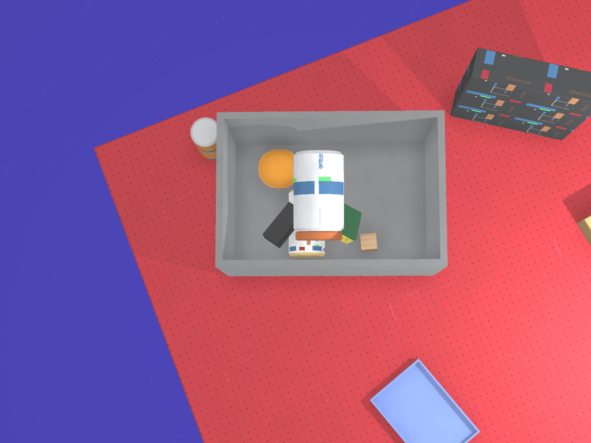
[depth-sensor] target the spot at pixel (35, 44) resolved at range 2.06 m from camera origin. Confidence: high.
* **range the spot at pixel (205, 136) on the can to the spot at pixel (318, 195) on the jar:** 0.17 m
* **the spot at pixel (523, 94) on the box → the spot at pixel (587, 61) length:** 0.23 m
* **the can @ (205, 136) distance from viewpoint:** 1.25 m
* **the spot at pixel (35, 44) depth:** 2.06 m
